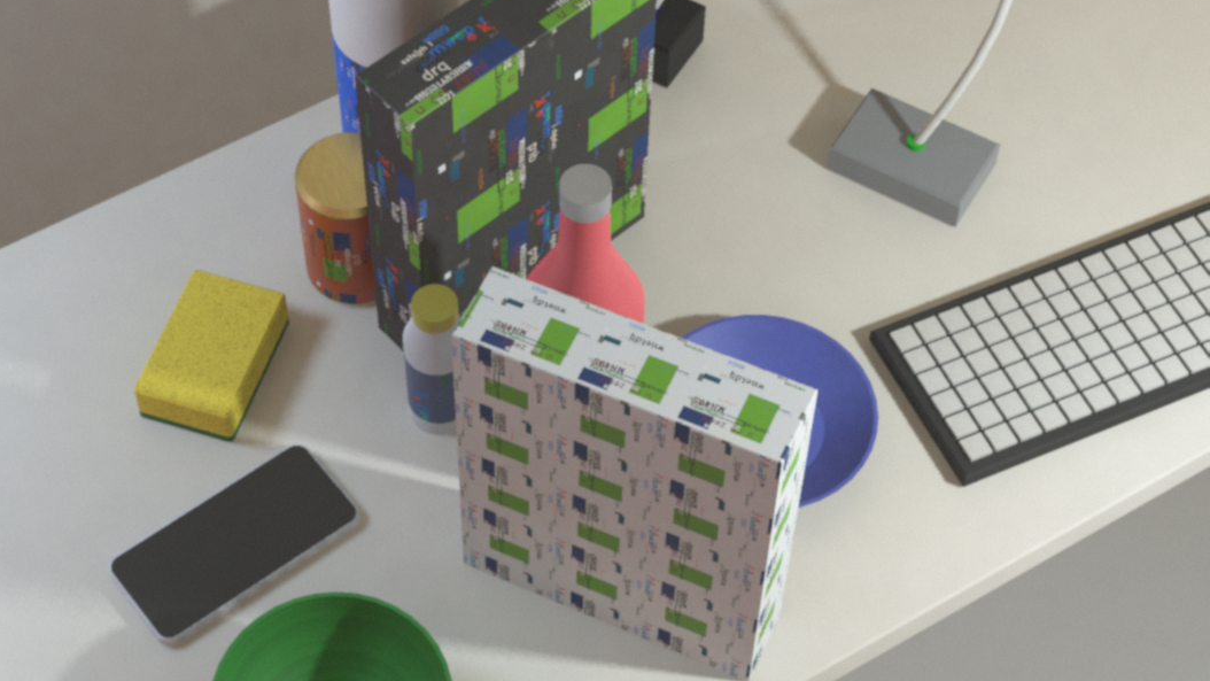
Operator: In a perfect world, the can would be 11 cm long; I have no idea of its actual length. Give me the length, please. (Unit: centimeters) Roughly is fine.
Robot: 12 cm.
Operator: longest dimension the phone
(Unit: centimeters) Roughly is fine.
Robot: 16 cm.
